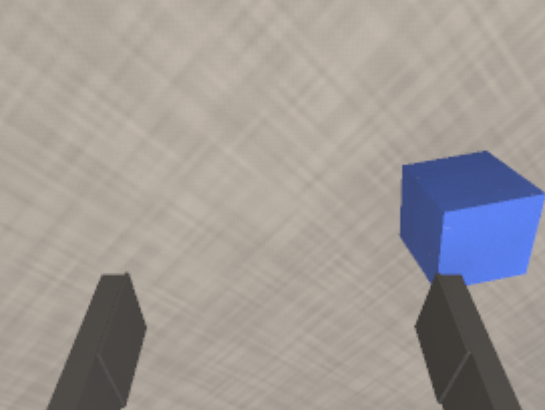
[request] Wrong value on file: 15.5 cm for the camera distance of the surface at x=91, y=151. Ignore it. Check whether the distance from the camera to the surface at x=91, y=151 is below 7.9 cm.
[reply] No.
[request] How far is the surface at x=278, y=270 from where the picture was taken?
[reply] About 14.4 cm.
